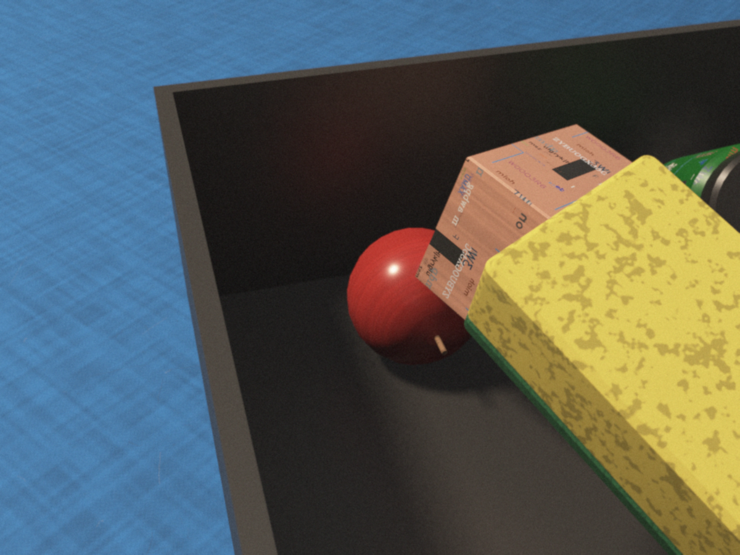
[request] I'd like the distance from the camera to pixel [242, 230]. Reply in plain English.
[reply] Close to 42.8 cm.
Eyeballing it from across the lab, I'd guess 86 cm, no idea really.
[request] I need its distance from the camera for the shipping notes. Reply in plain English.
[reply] About 42.8 cm.
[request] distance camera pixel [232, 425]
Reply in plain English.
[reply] The depth is 22.4 cm.
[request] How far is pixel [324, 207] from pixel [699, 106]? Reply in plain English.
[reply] Around 20.9 cm, point to point.
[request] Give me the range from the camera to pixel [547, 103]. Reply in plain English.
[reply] 43.2 cm from the camera.
